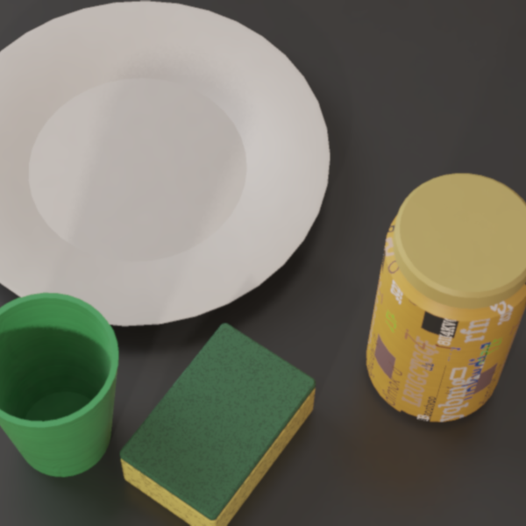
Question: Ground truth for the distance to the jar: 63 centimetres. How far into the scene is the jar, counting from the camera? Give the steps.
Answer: Distance ≈ 63.0 cm (as stated)
There's nothing to calculate: the depth is 63.0 cm.
